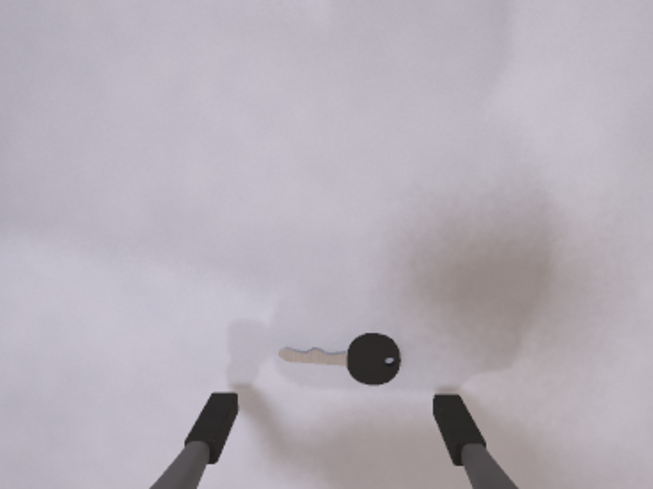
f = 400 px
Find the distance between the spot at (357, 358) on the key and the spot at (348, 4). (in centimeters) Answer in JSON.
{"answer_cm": 12.1}
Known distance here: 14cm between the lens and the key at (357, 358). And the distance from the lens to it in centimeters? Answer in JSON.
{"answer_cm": 14}
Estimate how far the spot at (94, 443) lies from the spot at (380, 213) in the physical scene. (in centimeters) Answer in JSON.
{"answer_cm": 14.5}
